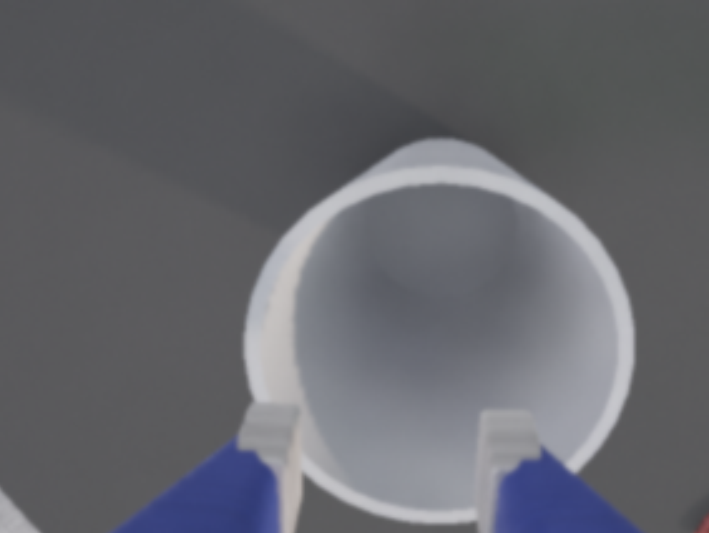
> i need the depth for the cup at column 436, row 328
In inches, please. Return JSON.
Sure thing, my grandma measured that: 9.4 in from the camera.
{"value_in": 9.4}
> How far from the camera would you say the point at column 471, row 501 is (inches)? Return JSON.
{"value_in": 6.5}
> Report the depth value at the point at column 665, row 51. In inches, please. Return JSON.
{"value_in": 9.1}
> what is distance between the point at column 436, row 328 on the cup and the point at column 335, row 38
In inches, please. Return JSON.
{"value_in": 3.6}
